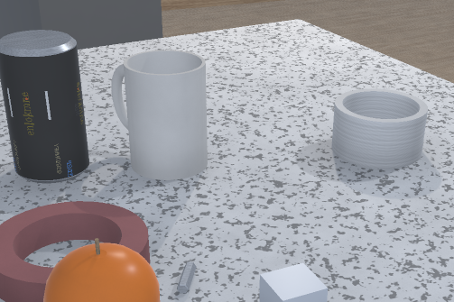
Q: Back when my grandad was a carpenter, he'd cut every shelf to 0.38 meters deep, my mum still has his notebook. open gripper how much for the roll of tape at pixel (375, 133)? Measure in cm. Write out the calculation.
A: Depth: about 71.8 cm
Opposite edges: (333, 124), (423, 132)
Size in pixels = sqrt((423 - 333)^2 + (132 - 124)^2) = 90 px
Focal length: about 740 px
Physical size = depth * size in pixels / focal length = 71.8 * 90 / 740 = 8.7 cm
